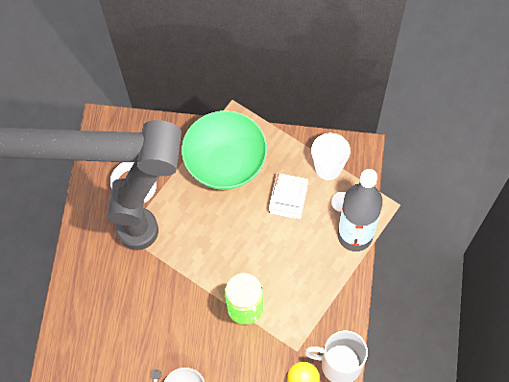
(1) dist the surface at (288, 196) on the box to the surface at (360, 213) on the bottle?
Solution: 0.24 m
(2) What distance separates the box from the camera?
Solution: 1.95 m
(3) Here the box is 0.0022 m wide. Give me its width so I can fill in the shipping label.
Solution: 0.0022 m can't be right. It looks like about 0.07 m.
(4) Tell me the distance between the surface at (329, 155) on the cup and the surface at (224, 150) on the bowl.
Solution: 0.23 m
